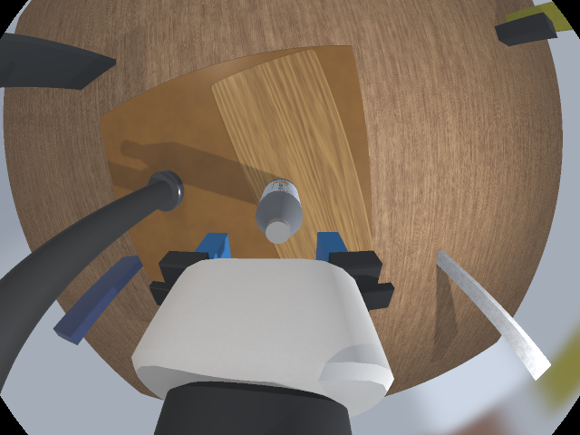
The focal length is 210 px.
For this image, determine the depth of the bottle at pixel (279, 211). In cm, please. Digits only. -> 27.6
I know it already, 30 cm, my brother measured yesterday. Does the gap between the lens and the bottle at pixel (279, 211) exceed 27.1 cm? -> yes
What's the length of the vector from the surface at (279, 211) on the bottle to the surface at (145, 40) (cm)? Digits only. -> 198.3
